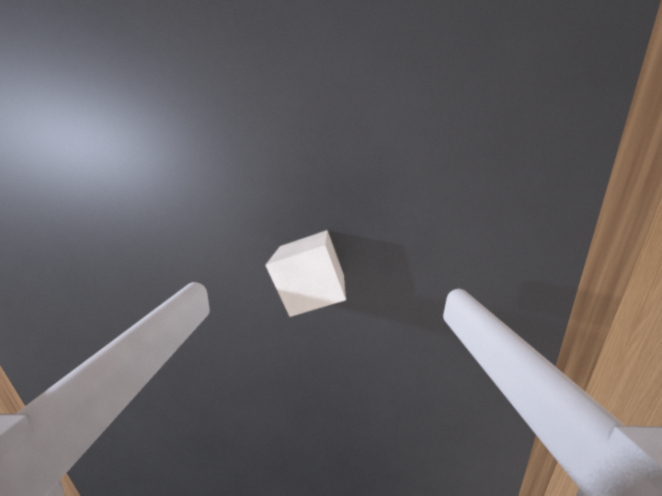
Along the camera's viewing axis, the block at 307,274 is 4.3 inches out.
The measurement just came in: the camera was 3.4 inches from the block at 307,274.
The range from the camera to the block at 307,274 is 3.4 inches.
